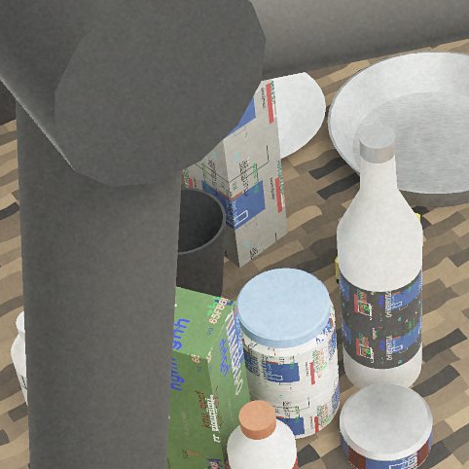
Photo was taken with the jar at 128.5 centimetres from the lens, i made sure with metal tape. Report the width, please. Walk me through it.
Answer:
Depth = 128.5 cm (your figure)
Endpoints: (244, 359), (336, 347)
Span in pixels = √((336 − 244)² + (359 − 347)²) = 93 px
Focal length ≈ 1340 px
Real span = depth × span in pixels ÷ focal length = 128.5 × 93 ÷ 1340 = 8.9 cm
